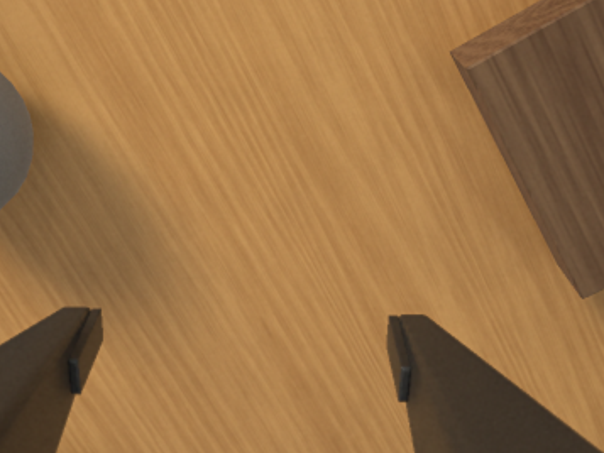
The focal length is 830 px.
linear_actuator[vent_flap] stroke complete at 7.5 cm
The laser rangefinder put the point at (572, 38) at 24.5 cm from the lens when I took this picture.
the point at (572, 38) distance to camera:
24.5 cm.
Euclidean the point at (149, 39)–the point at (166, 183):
5 cm.
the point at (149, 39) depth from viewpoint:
27.4 cm.
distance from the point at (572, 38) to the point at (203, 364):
17.6 cm.
